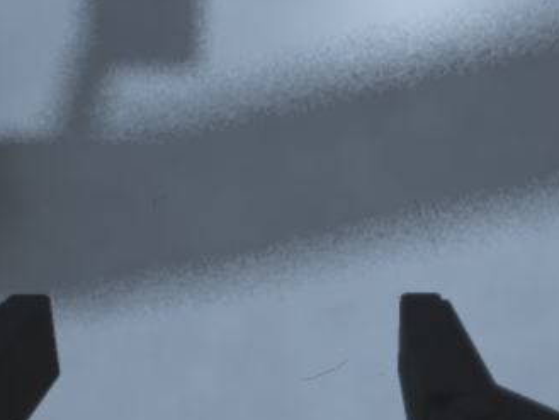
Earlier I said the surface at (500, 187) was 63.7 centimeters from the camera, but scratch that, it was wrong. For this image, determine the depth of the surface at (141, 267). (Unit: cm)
The camera sees the surface at (141, 267) at a depth of 27.4 cm.

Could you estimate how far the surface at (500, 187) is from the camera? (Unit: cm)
The camera is separated from the surface at (500, 187) by 26.1 cm.

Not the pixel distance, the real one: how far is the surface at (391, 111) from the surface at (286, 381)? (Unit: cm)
Going straight from the surface at (391, 111) to the surface at (286, 381) covers 11.9 cm.

